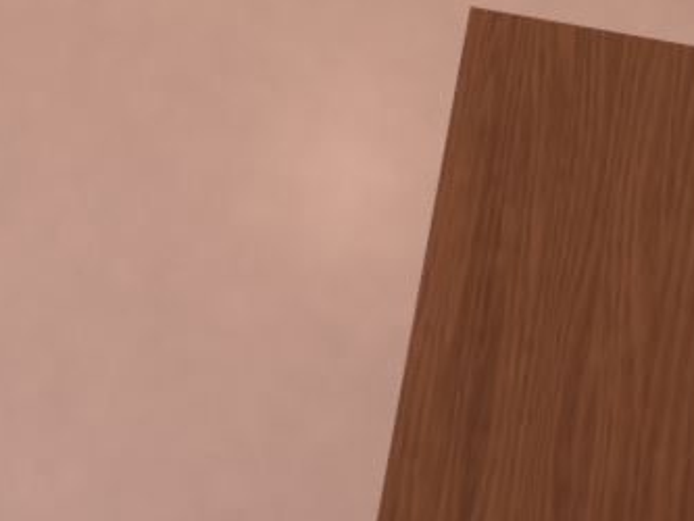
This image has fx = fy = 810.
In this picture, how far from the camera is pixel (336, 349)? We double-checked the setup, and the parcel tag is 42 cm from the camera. 107.3 cm
